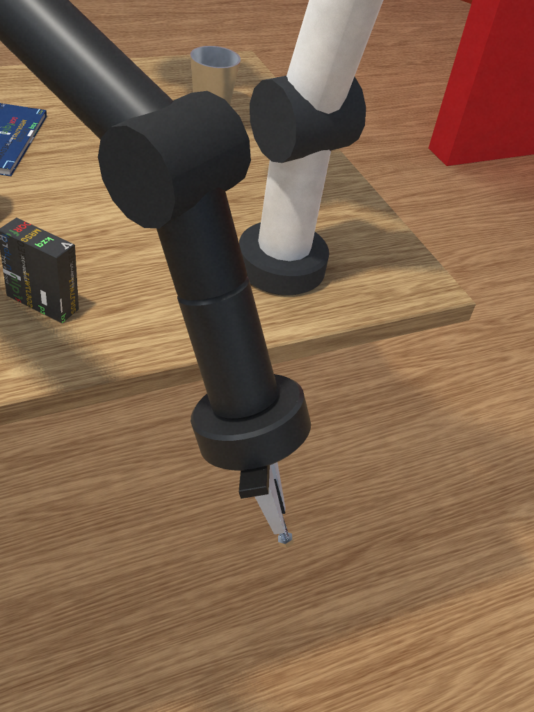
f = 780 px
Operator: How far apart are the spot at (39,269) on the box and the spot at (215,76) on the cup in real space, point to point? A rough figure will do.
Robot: about 0.46 metres
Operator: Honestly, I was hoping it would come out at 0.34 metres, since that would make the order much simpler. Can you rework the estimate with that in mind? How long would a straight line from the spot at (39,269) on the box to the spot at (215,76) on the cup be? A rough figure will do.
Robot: about 0.46 metres
